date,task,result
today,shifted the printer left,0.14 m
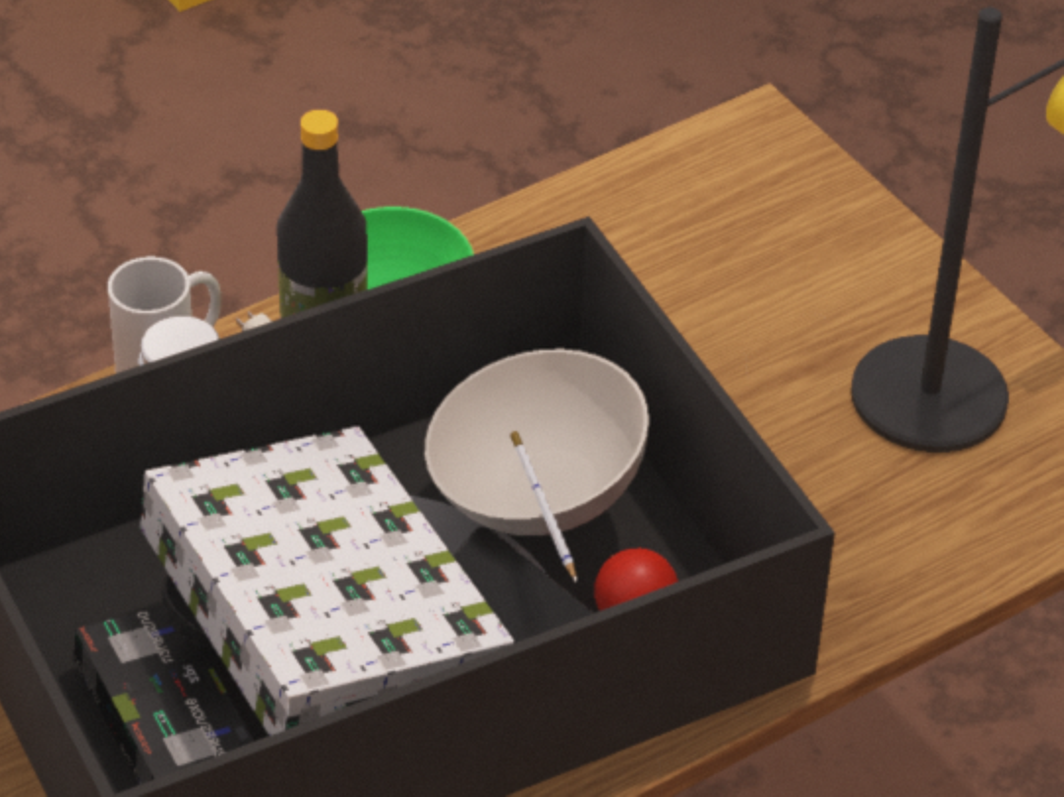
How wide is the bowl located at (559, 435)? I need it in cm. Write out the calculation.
Depth ≈ 262.5 cm
Opposite edges: (425, 442), (644, 442)
Apparent span = 644 - 425 = 219 px
Focal length ≈ 3200 px
Actual span = depth · apparent span / focal length = 262.5 · 219 / 3200 = 18.0 cm
